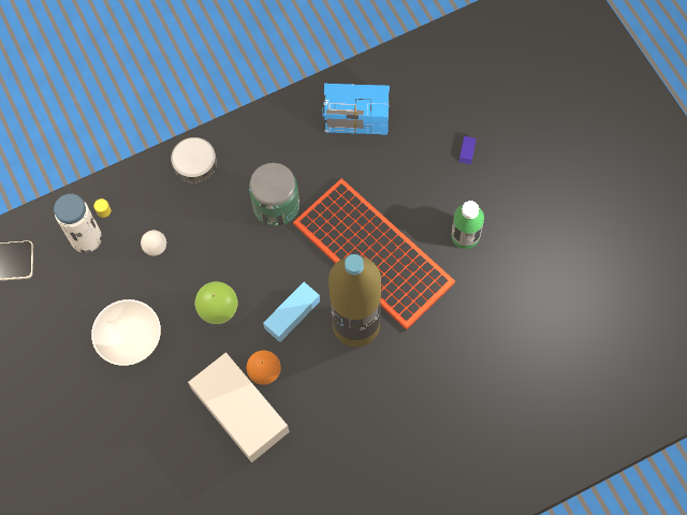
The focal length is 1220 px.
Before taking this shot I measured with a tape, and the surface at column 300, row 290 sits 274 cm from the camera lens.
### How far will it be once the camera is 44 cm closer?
230 cm

